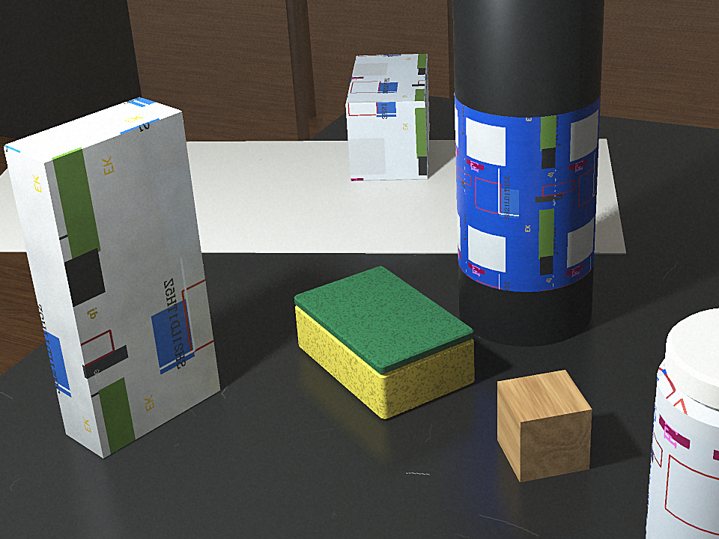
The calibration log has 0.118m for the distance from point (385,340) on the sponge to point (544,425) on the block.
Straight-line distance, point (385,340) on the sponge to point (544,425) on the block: 0.118m.
